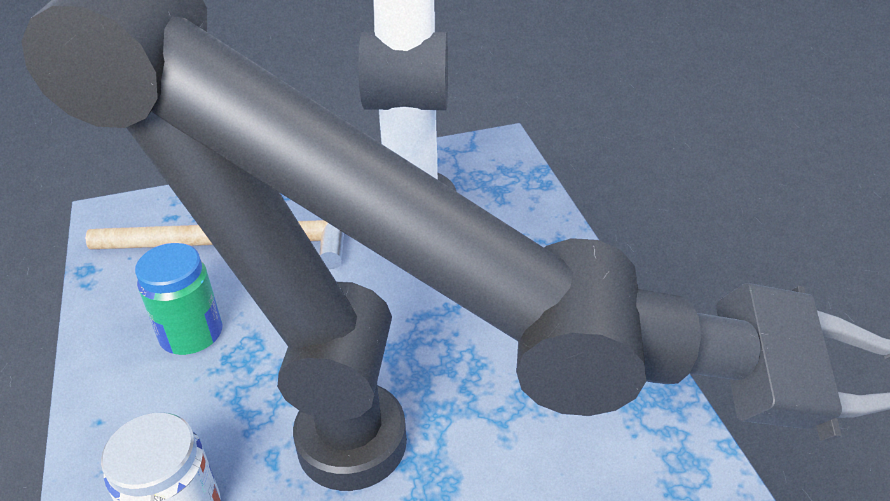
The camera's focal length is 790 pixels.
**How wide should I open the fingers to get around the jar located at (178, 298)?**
about 65 millimetres

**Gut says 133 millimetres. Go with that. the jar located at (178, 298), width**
about 65 millimetres

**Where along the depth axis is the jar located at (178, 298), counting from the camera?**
about 767 millimetres

